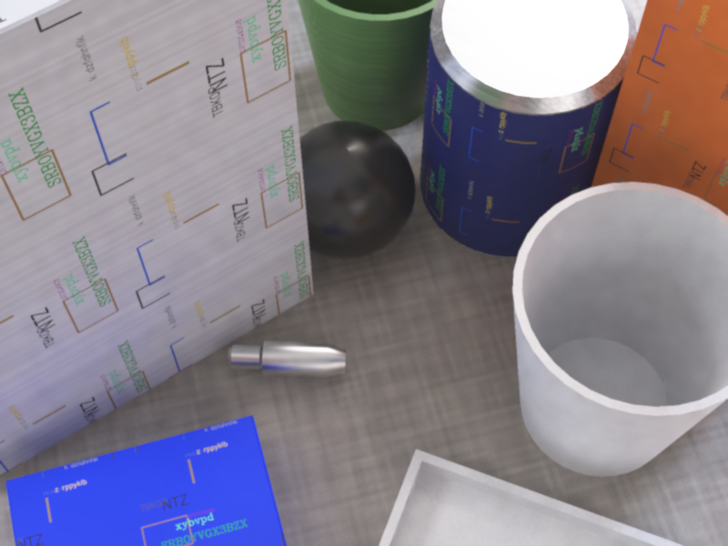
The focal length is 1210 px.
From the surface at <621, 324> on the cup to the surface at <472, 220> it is 72 millimeters.
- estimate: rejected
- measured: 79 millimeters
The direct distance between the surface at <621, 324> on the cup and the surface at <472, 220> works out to 79 millimeters.
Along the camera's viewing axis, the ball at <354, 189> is 514 millimeters out.
